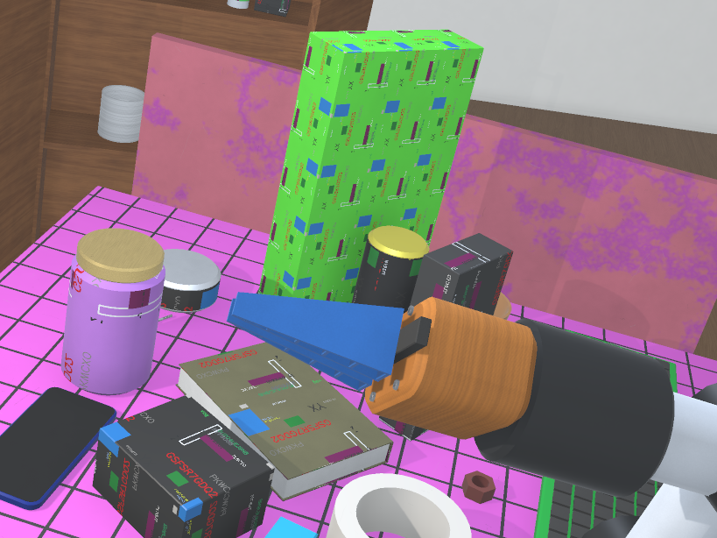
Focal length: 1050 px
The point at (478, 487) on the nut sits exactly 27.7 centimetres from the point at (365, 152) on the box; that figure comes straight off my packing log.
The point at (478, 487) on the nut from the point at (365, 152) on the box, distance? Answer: I get 27.7 centimetres.
